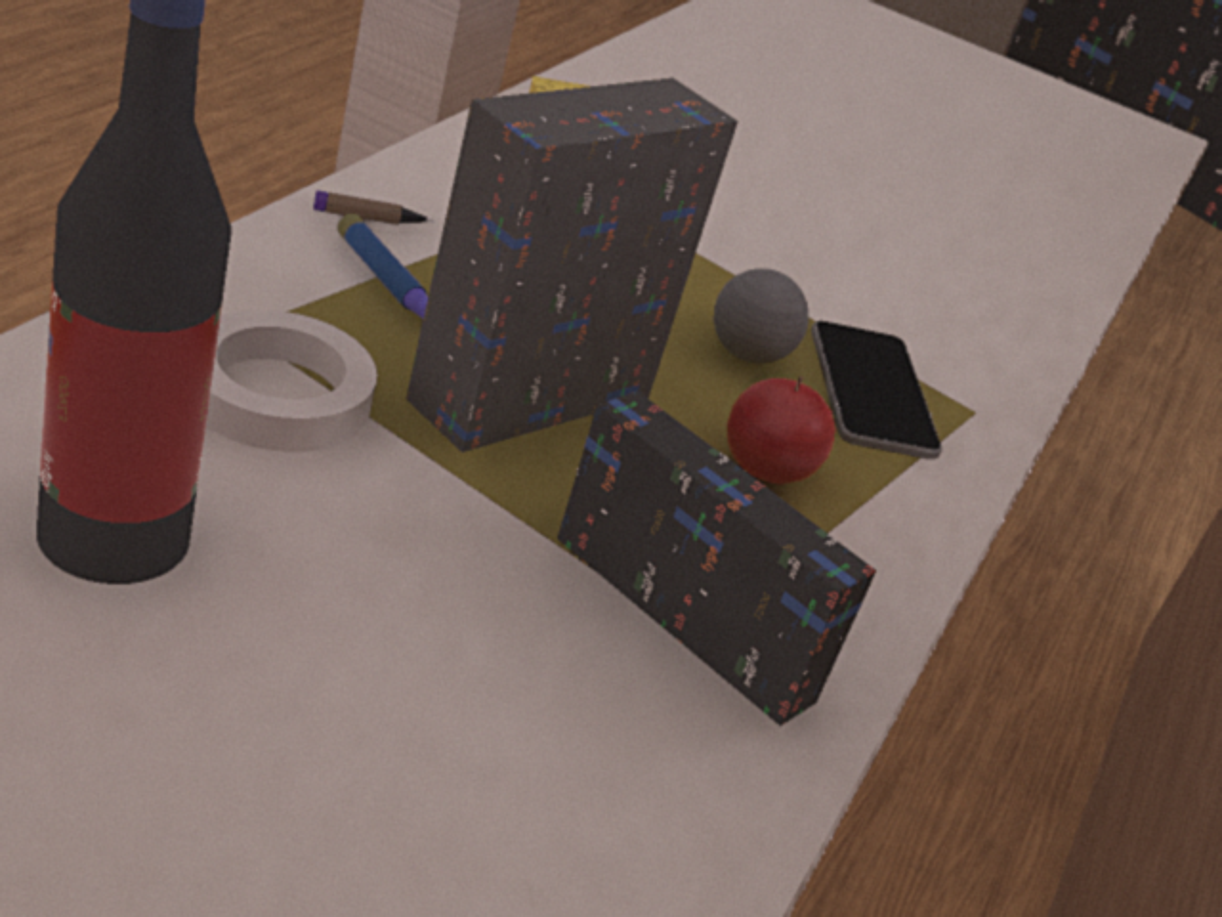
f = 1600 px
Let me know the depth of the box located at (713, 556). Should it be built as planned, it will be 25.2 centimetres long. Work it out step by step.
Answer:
Actual size ≈ 17.5 cm
Opposite edges: (581, 463), (838, 655)
Size in the image = √((838 - 581)² + (655 - 463)²) = 321 px
Depth = focal length · actual size / size in the image = 1600 · 17.5 / 321 = 87.2 cm
